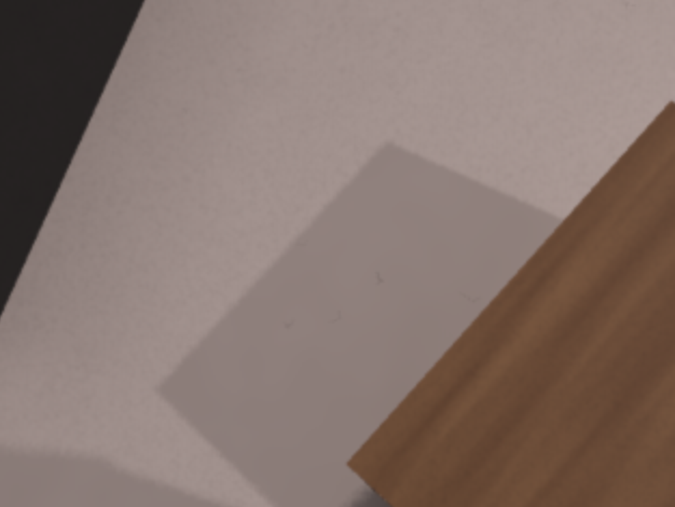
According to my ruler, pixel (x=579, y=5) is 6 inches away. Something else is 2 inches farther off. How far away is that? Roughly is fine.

8 inches

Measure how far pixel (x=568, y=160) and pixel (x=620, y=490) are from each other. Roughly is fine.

about 3 inches

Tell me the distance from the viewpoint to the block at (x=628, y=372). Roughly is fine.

about 3 inches

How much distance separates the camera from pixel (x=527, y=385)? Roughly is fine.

about 3 inches

